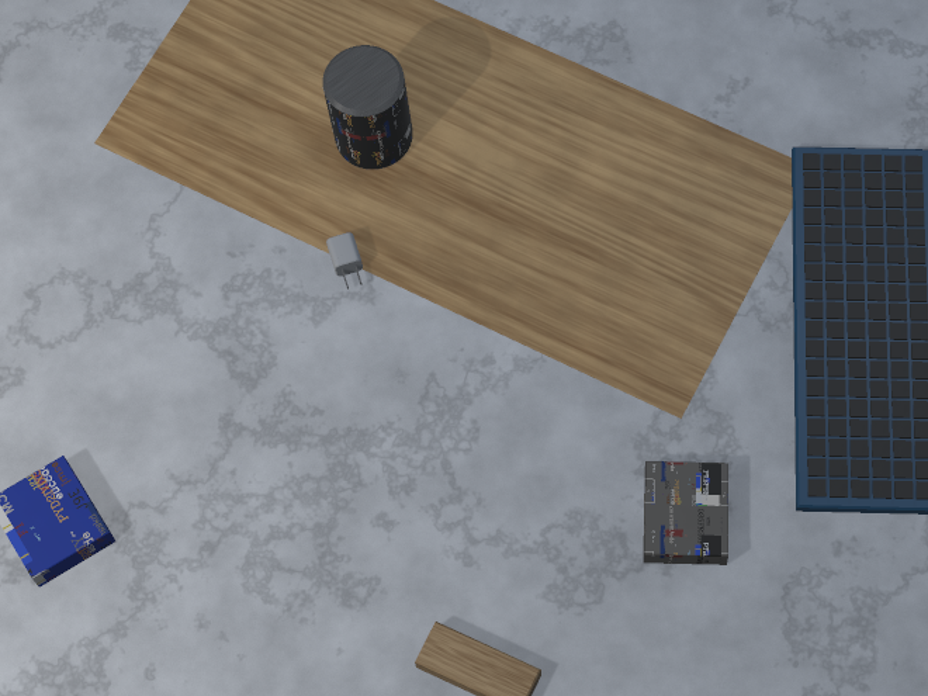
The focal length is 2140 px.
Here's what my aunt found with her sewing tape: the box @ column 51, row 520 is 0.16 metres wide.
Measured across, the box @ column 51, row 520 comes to 0.16 metres.
